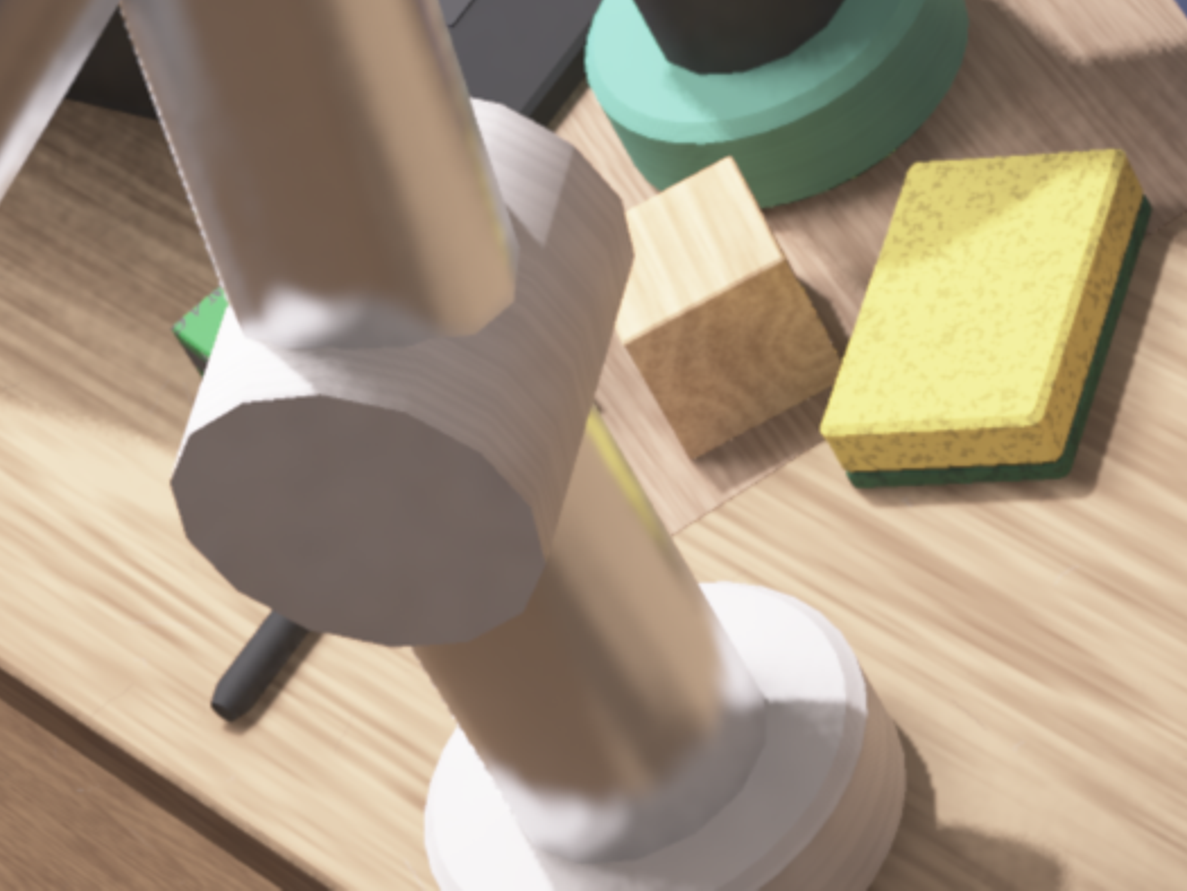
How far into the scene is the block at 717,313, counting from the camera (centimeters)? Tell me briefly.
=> Roughly 204cm from the viewpoint.
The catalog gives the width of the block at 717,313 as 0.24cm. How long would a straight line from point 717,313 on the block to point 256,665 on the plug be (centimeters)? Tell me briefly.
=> Roughly 16cm.
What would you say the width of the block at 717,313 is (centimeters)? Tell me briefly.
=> About 5cm, going by the photo. Is 0.24cm a typo?
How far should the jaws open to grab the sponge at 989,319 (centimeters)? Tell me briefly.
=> The sponge at 989,319: about 7cm.
